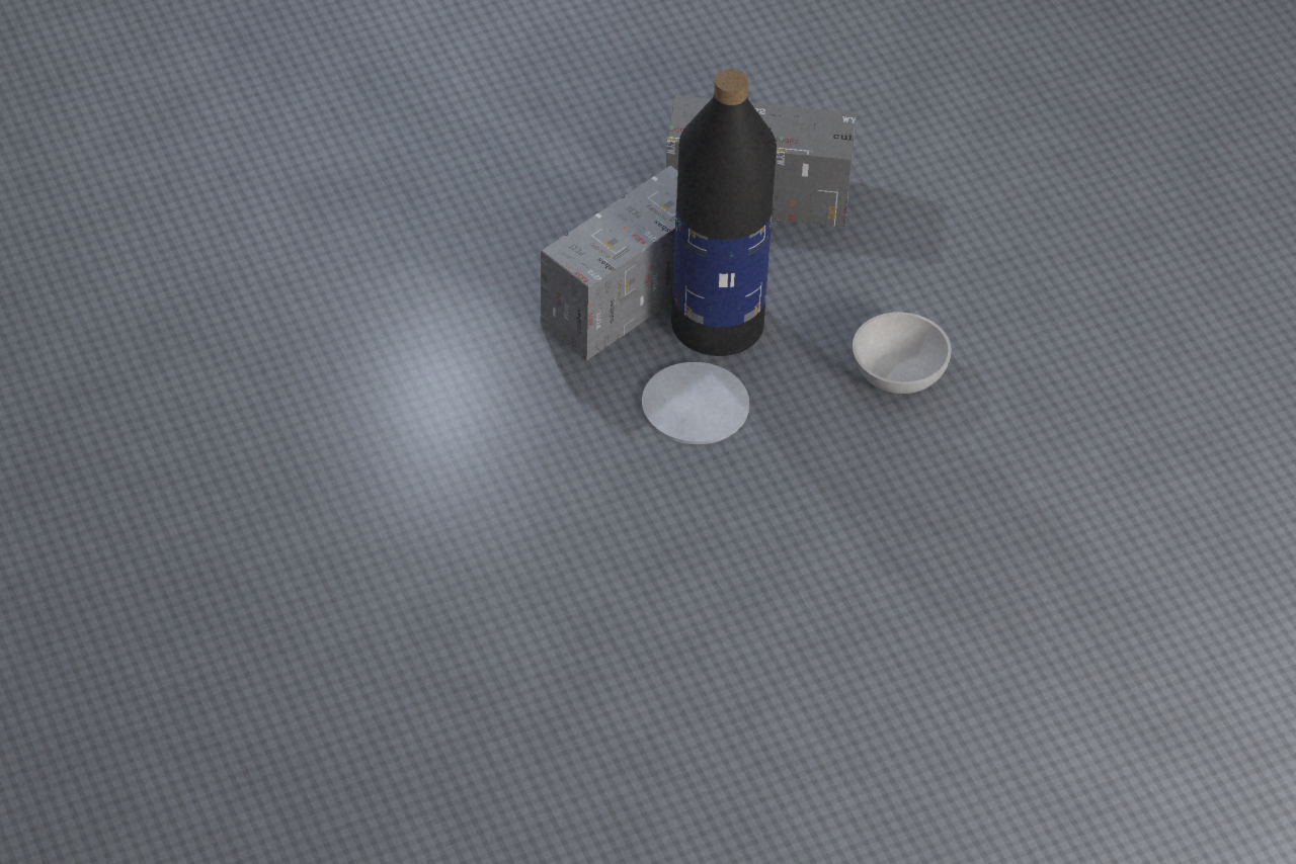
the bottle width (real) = 0.09 metres
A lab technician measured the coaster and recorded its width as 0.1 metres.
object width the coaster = 0.1 metres
